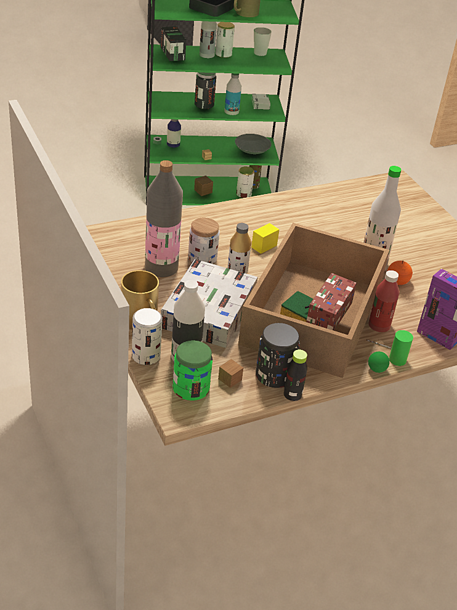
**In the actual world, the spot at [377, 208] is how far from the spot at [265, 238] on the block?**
The straight-line distance between the spot at [265, 238] on the block and the spot at [377, 208] is 0.31m.

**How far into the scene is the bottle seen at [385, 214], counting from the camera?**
The bottle seen at [385, 214] is at a depth of 2.3m.

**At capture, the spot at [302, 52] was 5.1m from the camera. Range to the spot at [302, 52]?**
The camera sees the spot at [302, 52] at a depth of 5.1m.

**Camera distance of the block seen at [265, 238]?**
Along the camera's viewing axis, the block seen at [265, 238] is 2.43m out.

